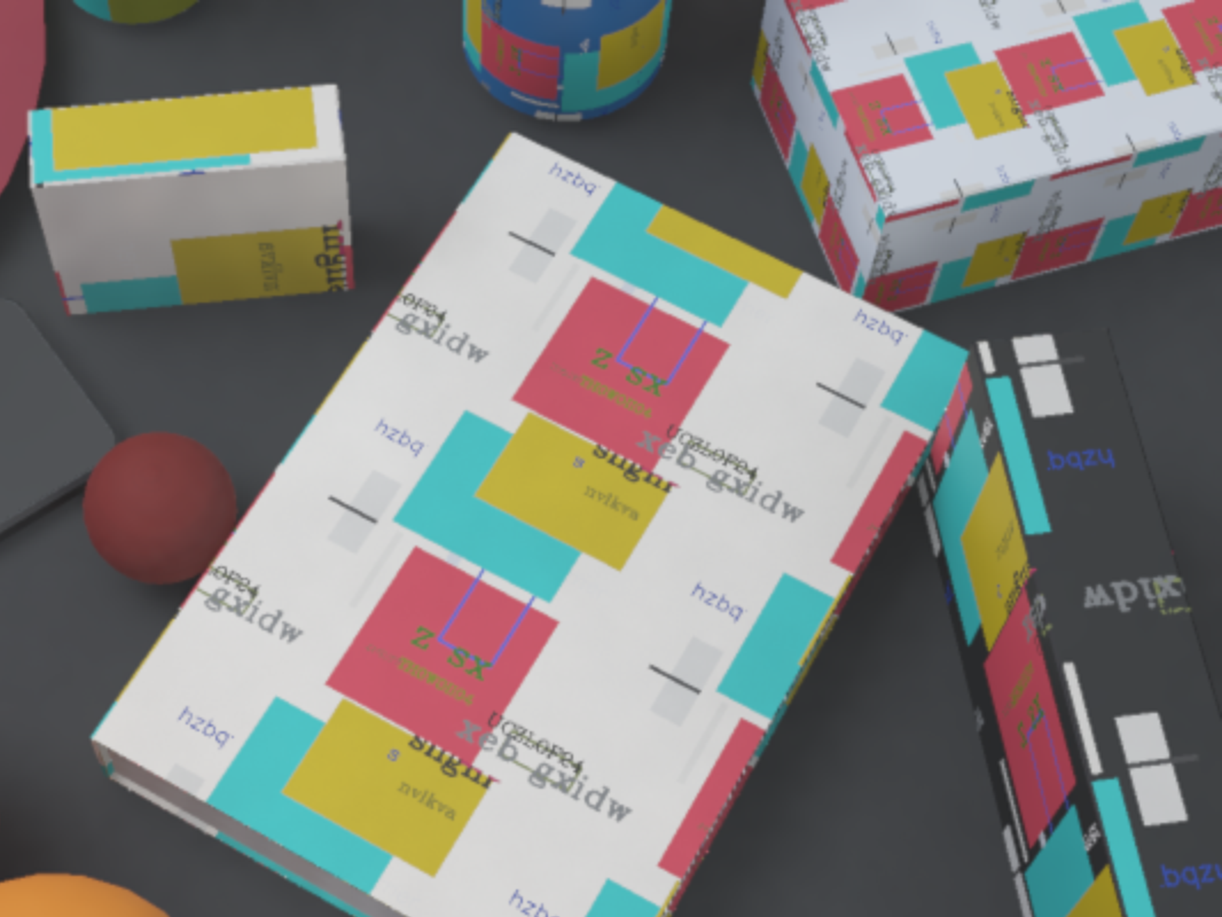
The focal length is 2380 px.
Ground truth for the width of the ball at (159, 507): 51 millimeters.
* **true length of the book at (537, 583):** 277 millimeters
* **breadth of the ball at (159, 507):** 51 millimeters
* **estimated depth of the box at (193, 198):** 823 millimeters
